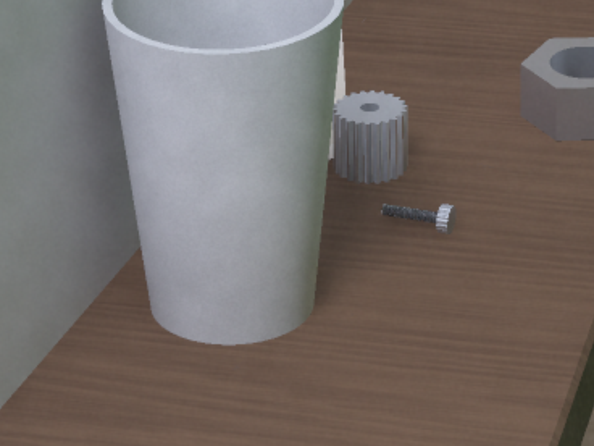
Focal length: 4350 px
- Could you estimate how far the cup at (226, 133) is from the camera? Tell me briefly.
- Estimated at 1.33 meters.
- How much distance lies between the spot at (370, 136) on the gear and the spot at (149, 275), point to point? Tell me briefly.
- Straight line: 0.12 meters.
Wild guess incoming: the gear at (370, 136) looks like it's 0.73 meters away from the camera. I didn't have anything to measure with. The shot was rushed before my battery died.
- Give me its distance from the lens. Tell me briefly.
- Maybe 1.46 meters.
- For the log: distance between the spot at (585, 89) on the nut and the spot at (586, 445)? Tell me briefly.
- roughly 0.77 meters
